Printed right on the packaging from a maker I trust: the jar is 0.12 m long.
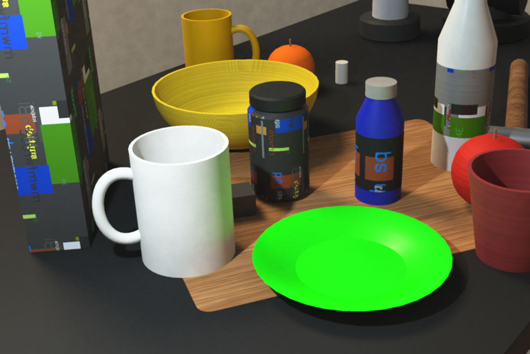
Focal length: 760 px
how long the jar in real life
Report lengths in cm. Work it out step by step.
True size = 12.0 cm (from the question)
Answer: 12.0 cm
